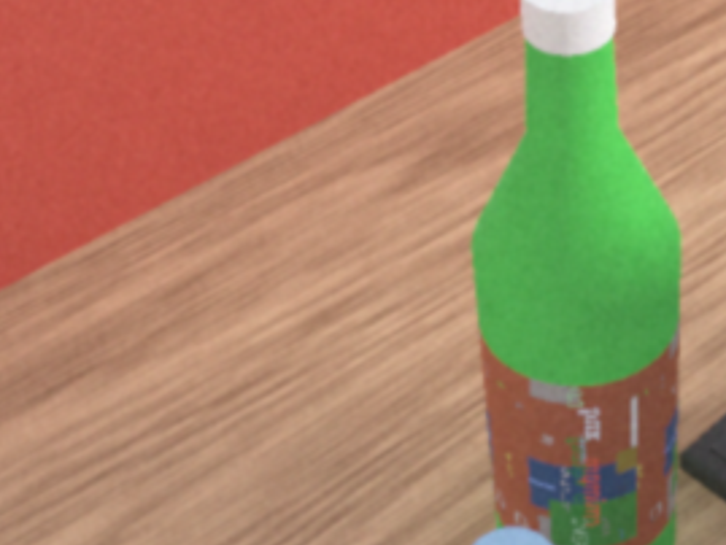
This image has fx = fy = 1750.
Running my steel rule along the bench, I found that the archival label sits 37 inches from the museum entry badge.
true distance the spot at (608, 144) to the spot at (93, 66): 14 inches
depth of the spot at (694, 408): 32 inches
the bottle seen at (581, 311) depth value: 24 inches
